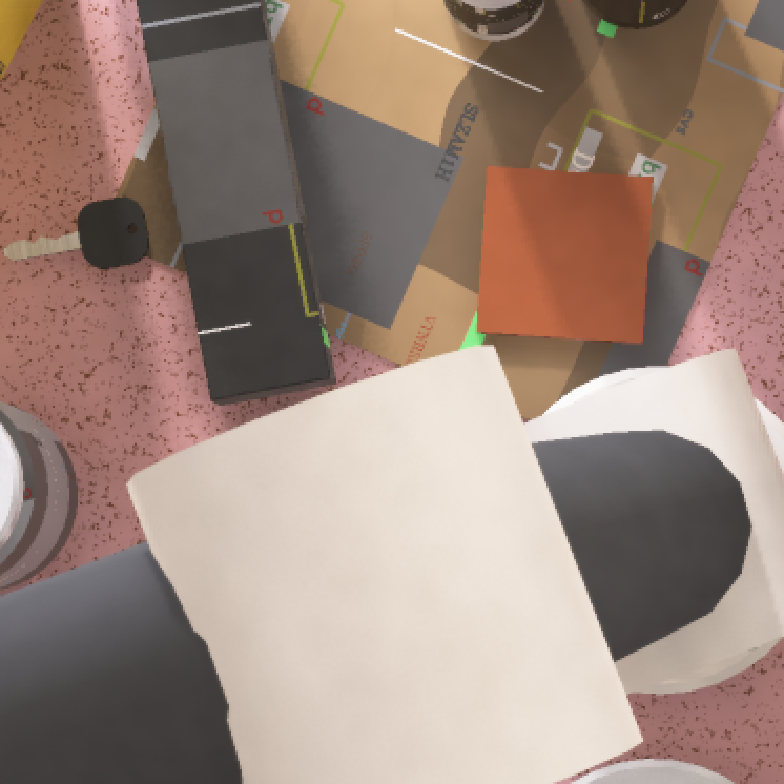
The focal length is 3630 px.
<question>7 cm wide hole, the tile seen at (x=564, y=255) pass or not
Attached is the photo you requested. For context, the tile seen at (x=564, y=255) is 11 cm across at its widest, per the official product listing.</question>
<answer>nope</answer>
